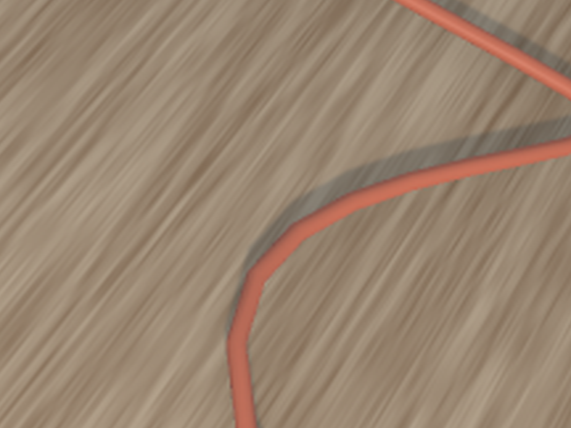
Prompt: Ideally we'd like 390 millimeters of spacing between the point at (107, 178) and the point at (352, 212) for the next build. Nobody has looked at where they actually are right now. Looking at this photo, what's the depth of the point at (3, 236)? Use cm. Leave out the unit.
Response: 28.1

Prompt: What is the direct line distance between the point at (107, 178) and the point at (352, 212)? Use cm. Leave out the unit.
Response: 5.7

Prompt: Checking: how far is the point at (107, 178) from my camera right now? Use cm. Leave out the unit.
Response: 29.5

